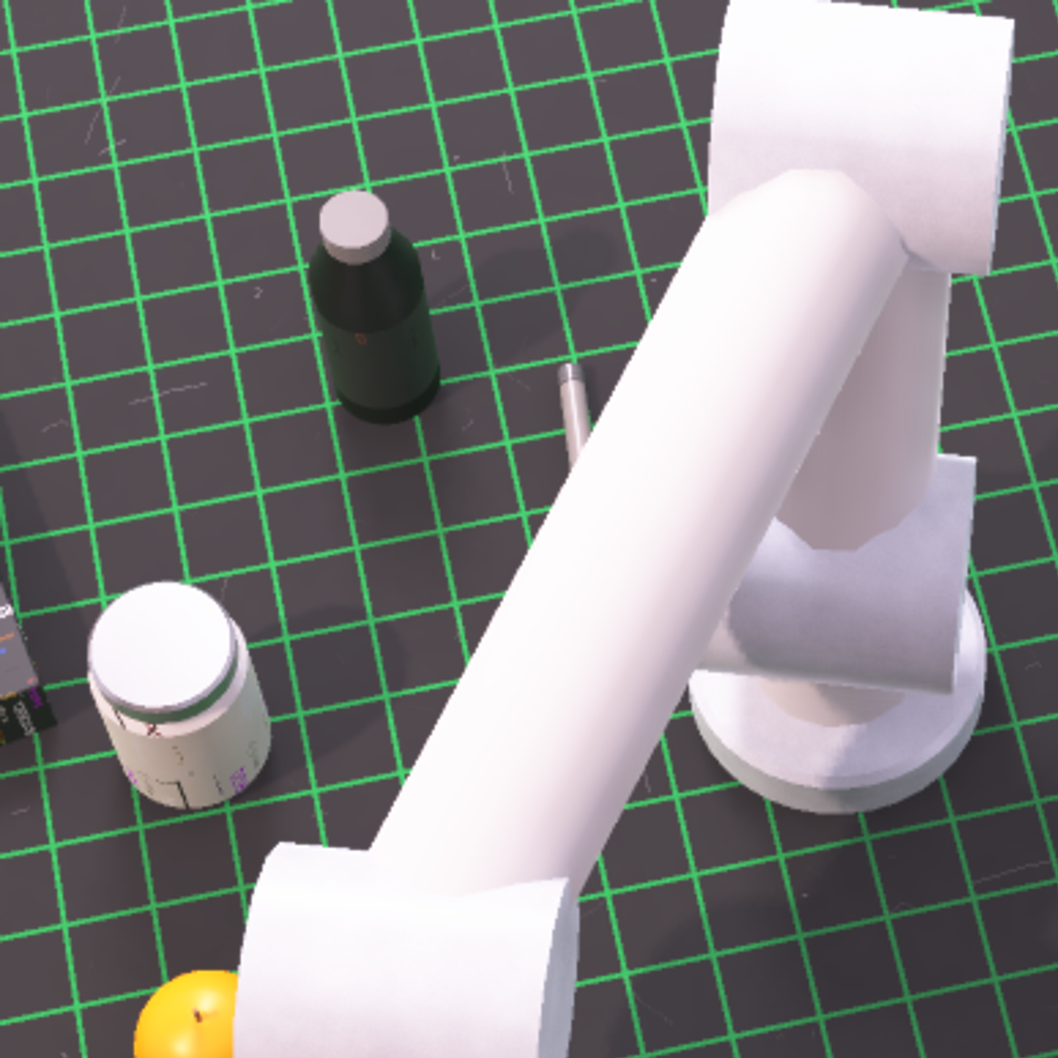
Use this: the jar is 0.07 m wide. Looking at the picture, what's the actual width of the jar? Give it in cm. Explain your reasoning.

Real size = 7.0 cm (from the question)
Answer: 7.0 cm
